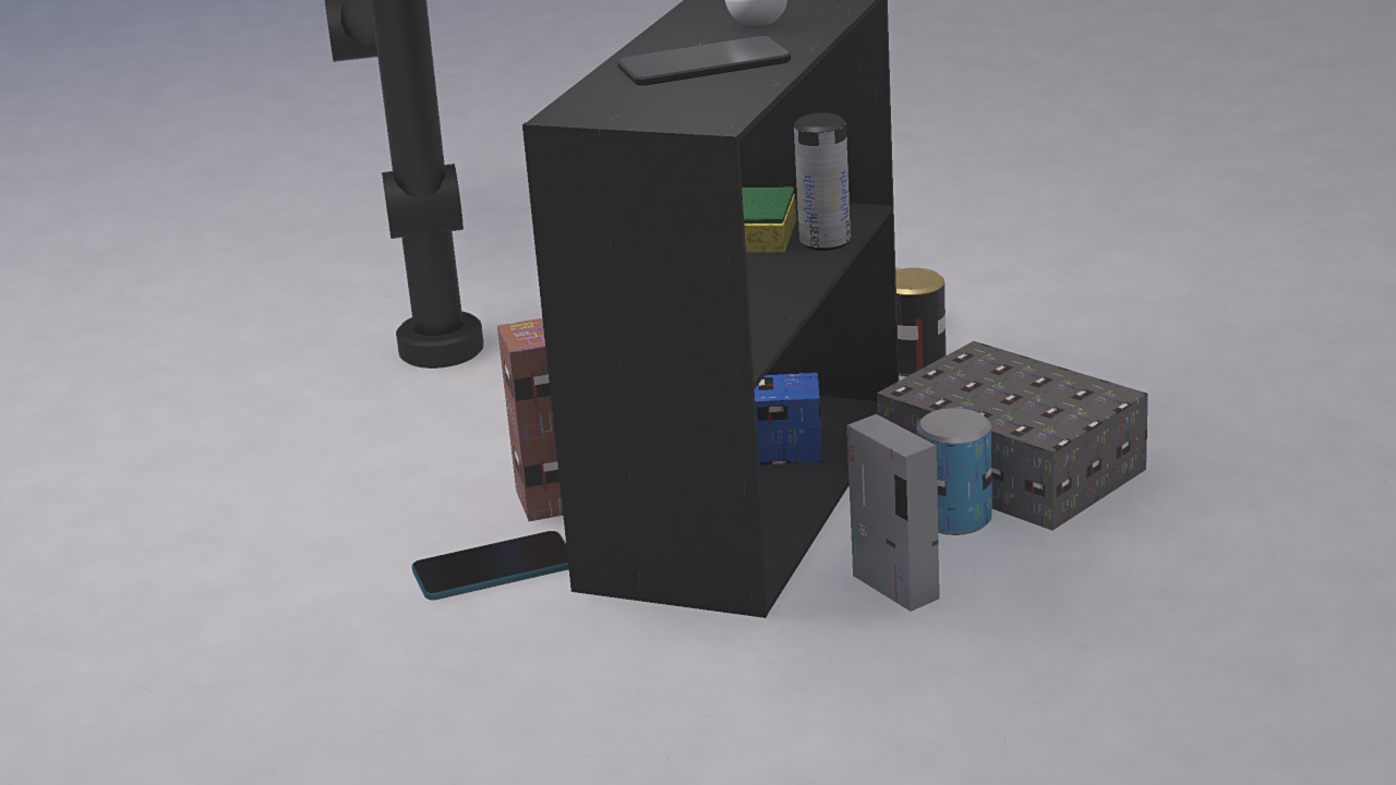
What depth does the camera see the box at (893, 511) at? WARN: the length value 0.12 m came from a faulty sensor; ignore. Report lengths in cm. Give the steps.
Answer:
Real span ≈ 17.6 cm
Endpoints: (890, 422), (898, 603)
Span in pixels = √((898 − 890)² + (603 − 422)²) = 181 px
Focal length ≈ 2210 px
Depth = focal length × real span / span in pixels = 2210 × 17.6 / 181 = 214.9 cm
